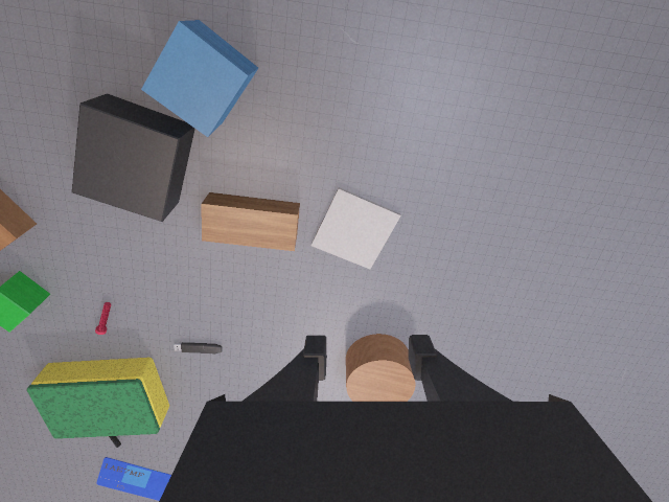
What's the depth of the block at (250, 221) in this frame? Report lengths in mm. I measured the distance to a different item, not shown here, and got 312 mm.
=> It's 326 mm away.
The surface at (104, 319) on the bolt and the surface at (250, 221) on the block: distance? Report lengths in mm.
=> It's about 178 mm.
